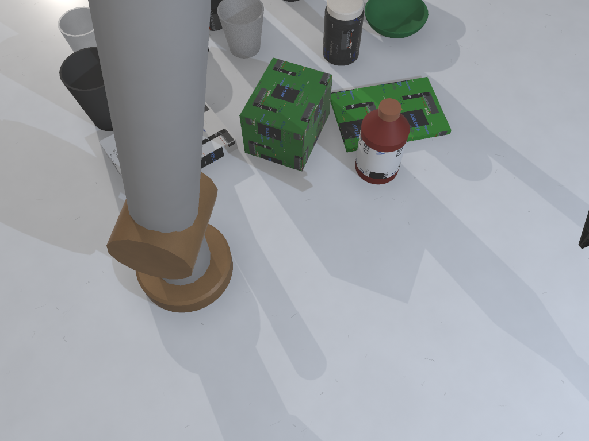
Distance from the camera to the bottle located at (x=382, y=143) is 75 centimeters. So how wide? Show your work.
Depth = 75.0 cm (your figure)
Edge pixels: (360, 135), (405, 146)
Apparent span = sqrt((405 - 360)^2 + (146 - 135)^2) = 46 px
Focal length ≈ 530 px
Actual span = depth * apparent span / focal length = 75.0 * 46 / 530 = 6.5 cm
